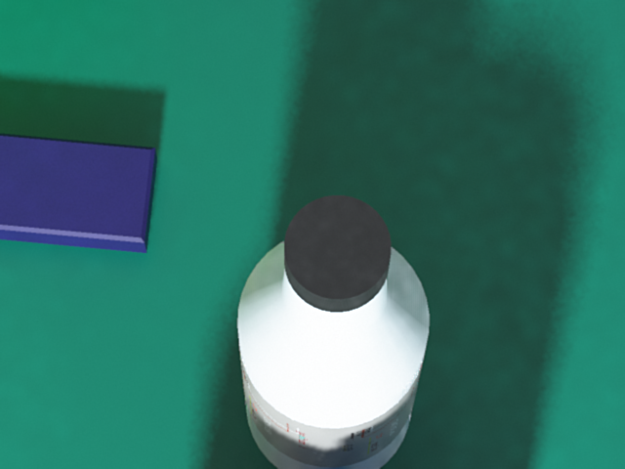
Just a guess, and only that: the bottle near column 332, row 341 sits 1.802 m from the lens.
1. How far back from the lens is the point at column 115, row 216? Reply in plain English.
The distance from the camera to the point at column 115, row 216 is 0.966 m.
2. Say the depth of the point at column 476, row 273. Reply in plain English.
Relative to the camera, the point at column 476, row 273 sits at a depth of 0.98 m.
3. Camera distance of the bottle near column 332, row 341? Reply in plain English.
The camera is separated from the bottle near column 332, row 341 by 0.79 m.
